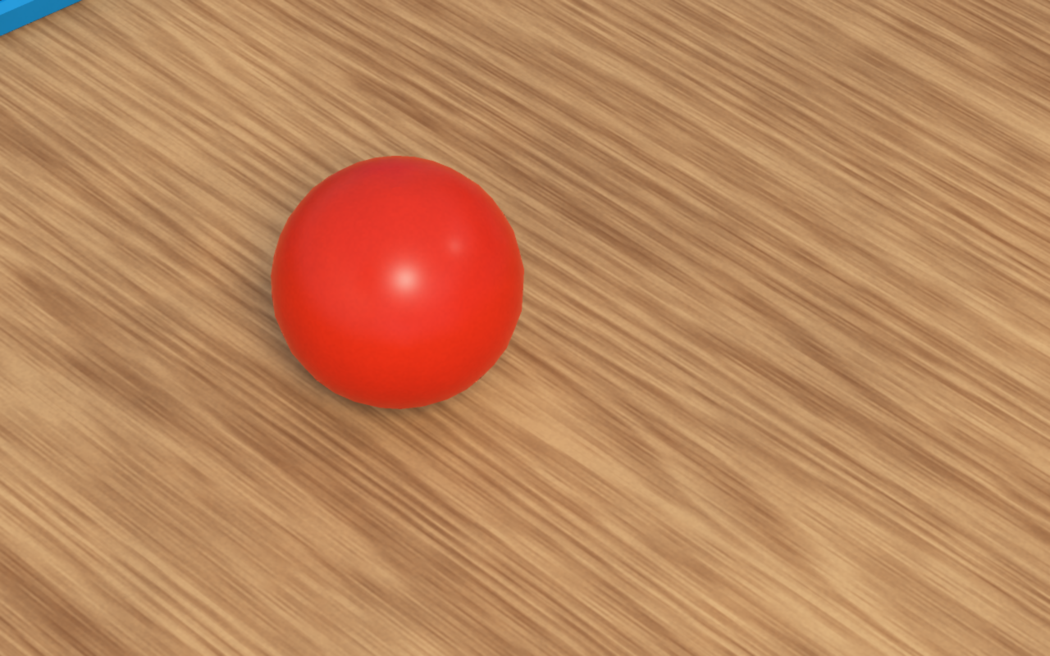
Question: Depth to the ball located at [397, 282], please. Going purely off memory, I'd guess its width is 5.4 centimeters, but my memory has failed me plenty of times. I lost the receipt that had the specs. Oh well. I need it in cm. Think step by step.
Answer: Actual size ~ 4.2 cm
Opposite edges: (285, 339), (511, 226)
Size in the image = sqrt((511 - 285)**2 + (339 - 226)**2) = 253 px
Focal length ~ 2610 px
Distance = focal length * actual size / size in the image = 2610 * 4.2 / 253 = 43.3 cm
